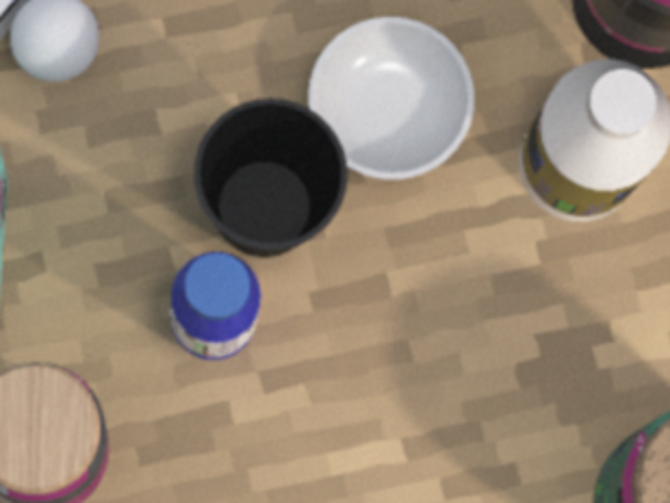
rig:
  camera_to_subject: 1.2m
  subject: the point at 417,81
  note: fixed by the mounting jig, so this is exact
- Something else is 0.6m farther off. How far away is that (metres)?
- It works out to 1.8m.
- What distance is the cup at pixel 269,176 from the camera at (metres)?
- 1.2m.
